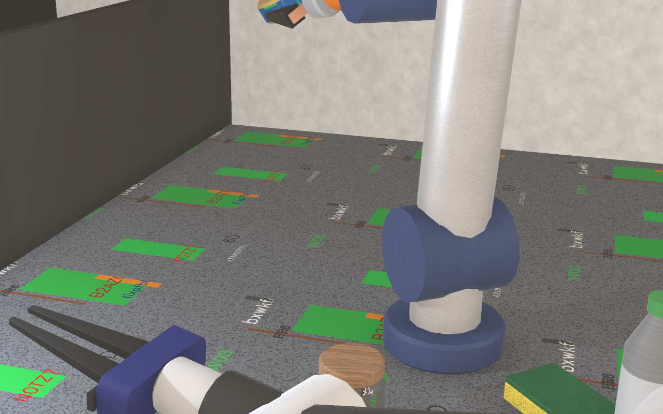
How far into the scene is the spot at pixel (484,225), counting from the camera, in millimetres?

946 mm

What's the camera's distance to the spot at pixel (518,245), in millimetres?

960 mm

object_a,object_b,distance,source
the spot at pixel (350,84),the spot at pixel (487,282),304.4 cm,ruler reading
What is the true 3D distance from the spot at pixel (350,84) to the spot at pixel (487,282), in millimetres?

3044 mm

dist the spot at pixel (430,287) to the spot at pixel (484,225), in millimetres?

87 mm

